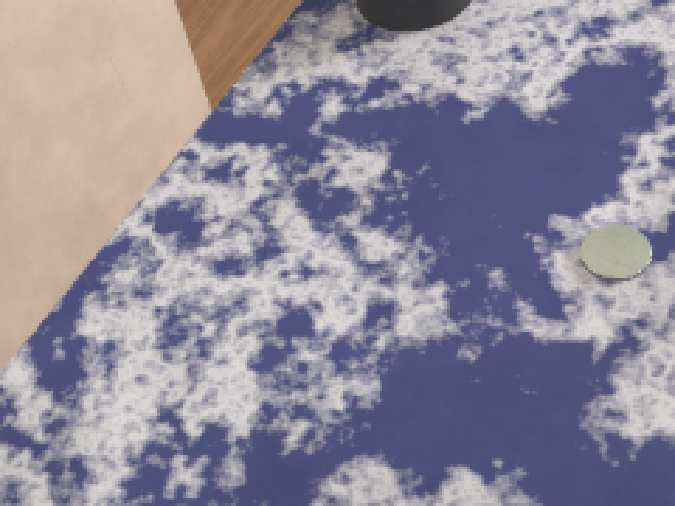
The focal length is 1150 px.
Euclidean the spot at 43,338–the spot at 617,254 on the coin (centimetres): 17
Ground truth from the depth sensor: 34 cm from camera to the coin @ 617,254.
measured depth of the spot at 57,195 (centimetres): 83
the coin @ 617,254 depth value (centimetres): 34
